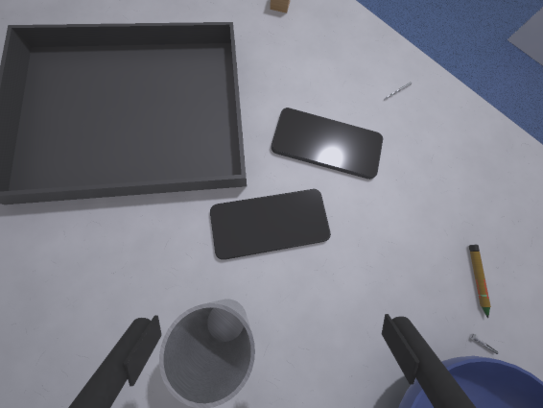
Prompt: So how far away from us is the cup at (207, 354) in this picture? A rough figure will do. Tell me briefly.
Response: Roughly 9 inches from the viewpoint.

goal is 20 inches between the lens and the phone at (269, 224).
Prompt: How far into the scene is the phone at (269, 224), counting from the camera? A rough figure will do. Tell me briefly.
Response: Somewhere near 12 inches.

